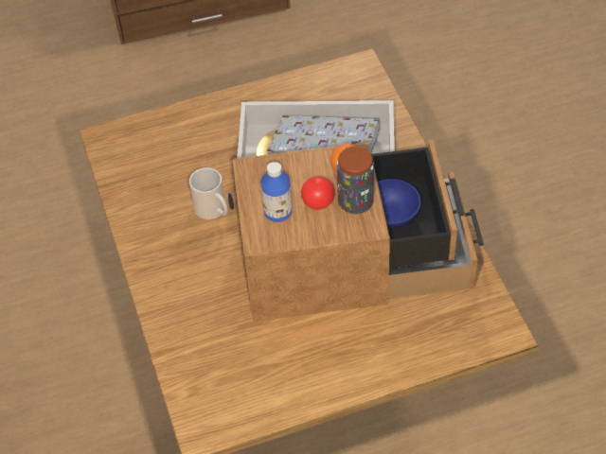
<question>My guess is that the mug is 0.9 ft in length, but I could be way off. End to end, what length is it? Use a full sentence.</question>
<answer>The true length of the mug, not its pixel size, is 0.4 ft.</answer>
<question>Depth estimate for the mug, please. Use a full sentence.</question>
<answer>The camera sees the mug at a depth of 9.3 ft.</answer>
